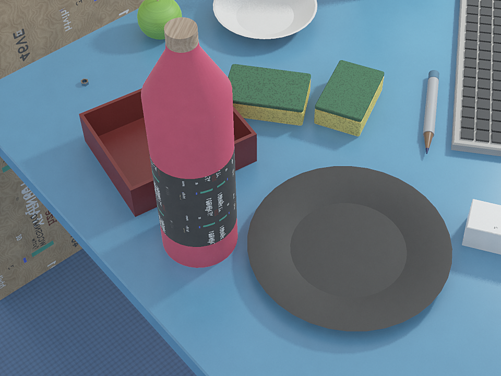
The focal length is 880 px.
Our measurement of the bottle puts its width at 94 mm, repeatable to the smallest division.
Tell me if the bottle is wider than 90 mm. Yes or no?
Yes

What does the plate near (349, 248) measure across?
253 mm wide.

